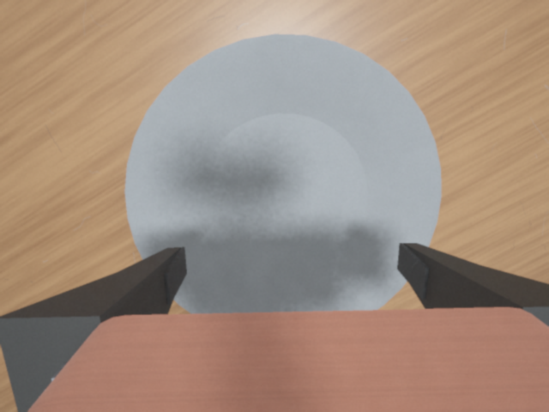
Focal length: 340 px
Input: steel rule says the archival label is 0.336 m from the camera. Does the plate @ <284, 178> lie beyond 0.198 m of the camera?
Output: yes
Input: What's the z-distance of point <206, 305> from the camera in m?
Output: Somewhere near 0.265 m.
